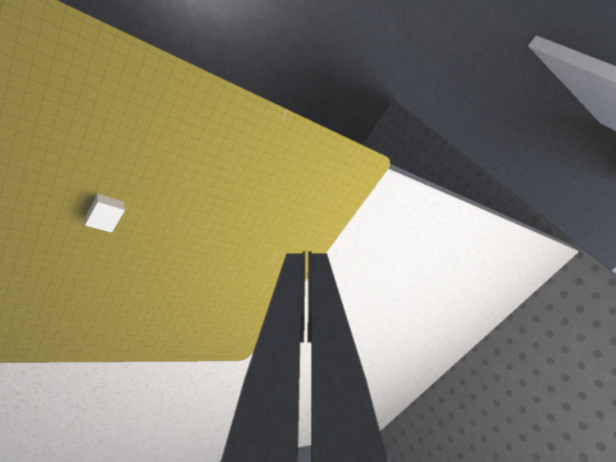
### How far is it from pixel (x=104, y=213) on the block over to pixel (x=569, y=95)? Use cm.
about 218 cm

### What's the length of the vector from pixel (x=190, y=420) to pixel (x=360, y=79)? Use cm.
about 119 cm

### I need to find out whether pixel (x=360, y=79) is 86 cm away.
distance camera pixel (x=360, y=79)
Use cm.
about 139.8 cm

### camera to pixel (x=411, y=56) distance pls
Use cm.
about 141.5 cm

